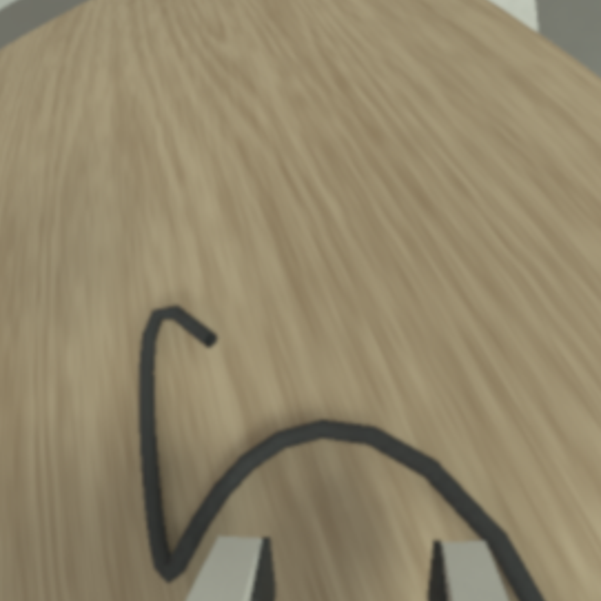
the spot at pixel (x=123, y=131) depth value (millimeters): 290
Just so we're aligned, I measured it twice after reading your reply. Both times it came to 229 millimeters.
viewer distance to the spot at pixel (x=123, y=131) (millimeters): 229
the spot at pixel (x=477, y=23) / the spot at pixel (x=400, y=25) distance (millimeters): 29
